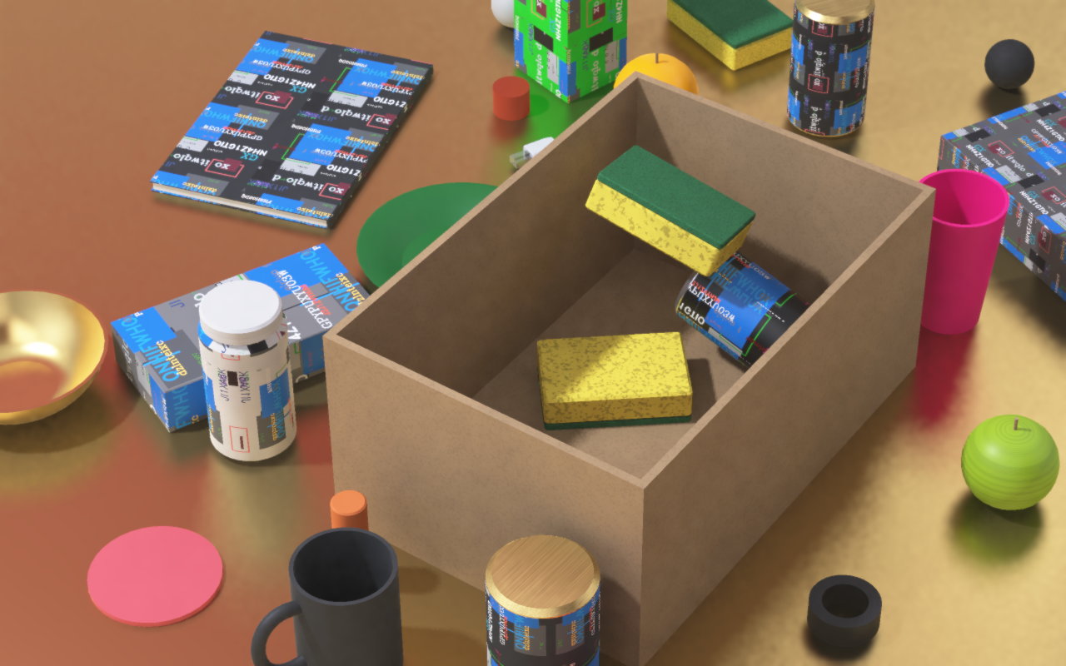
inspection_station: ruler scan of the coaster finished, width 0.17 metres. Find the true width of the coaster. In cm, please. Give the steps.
Physical size ≈ 17.0 cm (as stated)
So the width is 17.0 cm.
